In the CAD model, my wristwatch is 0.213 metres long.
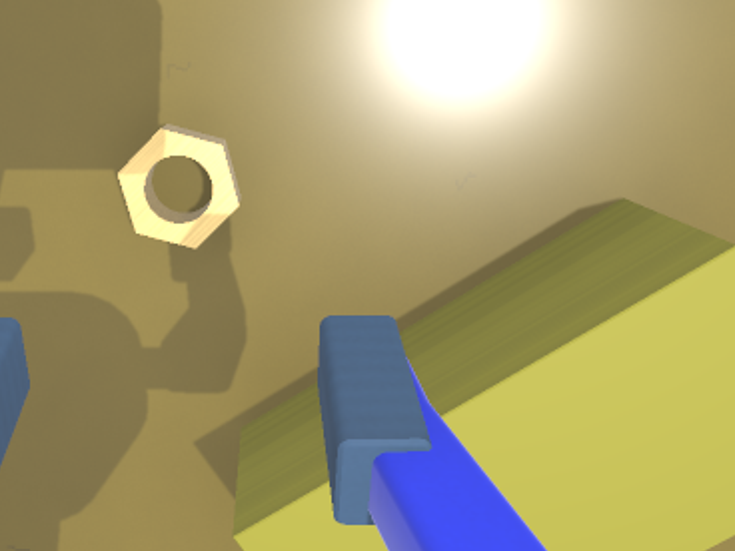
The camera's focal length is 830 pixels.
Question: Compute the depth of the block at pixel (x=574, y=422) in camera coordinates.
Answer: approximately 0.175 metres

